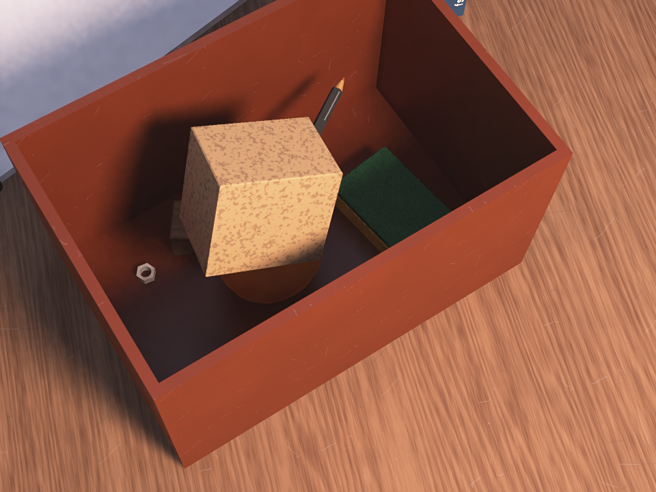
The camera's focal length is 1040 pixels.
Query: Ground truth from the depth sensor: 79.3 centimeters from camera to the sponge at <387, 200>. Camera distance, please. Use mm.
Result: 793 millimetres from the camera.
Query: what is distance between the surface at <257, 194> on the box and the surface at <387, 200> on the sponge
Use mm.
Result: I get 186 millimetres.
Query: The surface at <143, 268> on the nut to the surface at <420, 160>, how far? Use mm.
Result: I get 238 millimetres.
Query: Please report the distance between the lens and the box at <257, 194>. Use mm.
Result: The depth is 630 millimetres.
